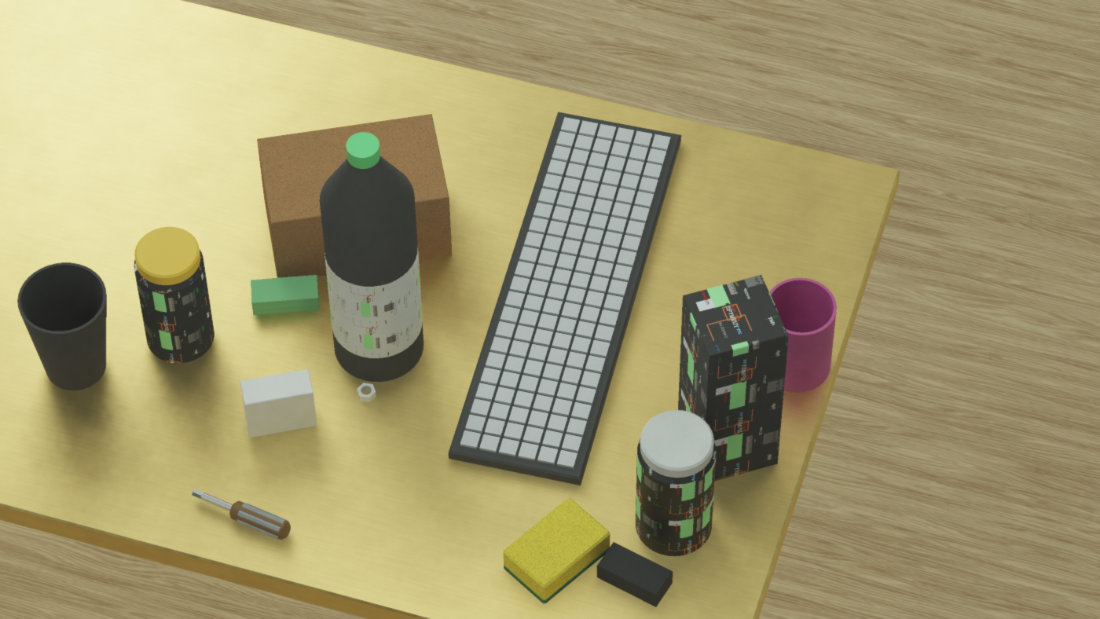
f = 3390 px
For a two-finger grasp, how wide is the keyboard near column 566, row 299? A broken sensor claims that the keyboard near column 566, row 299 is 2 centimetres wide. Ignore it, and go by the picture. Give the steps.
Distance from the camera ≈ 333.7 cm
Opposite edges: (504, 279), (629, 315)
Span in the image = √((629 − 504)² + (315 − 279)²) = 130 px
Real span = distance from the camera × span in the image / focal length = 333.7 × 130 / 3390 = 12.8 cm
